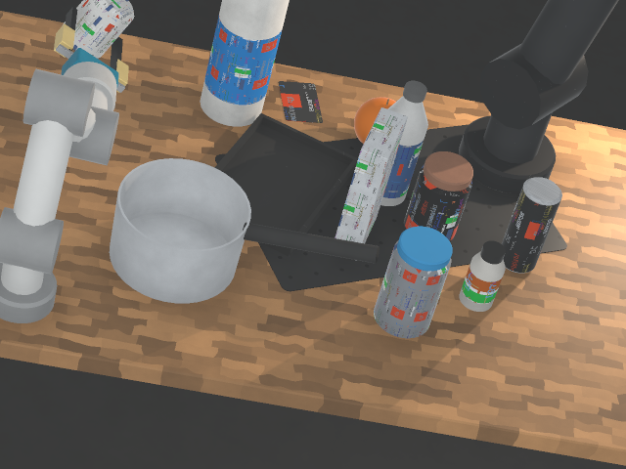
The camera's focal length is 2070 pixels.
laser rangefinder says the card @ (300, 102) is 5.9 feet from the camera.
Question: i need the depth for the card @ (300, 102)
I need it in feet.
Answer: 5.9 feet

